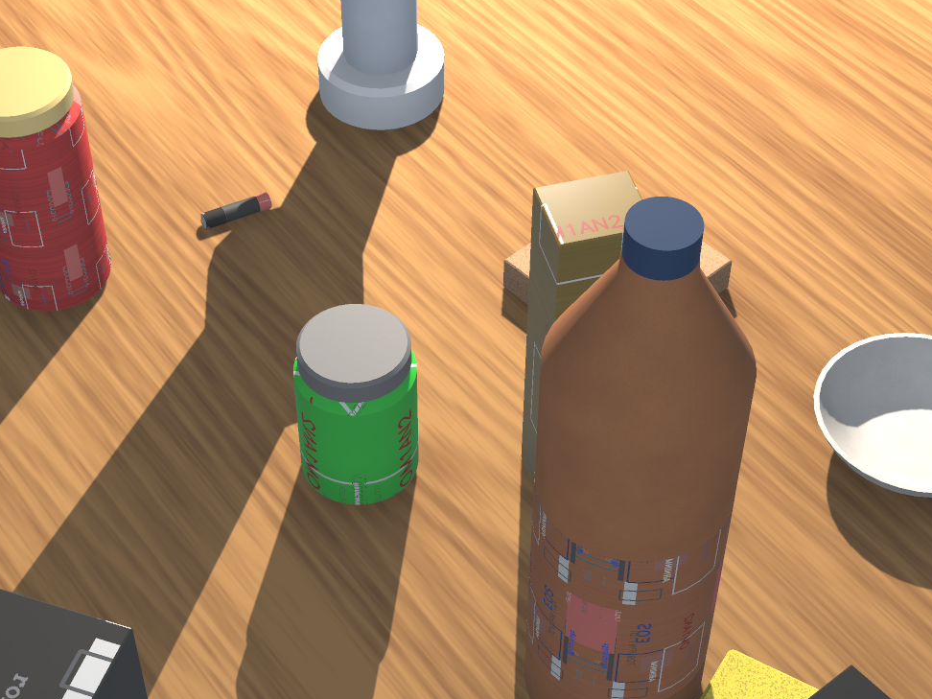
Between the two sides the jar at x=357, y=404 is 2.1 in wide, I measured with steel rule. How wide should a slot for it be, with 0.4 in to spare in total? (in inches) 2.5
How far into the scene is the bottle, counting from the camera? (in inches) 26
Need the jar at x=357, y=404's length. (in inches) 3.7
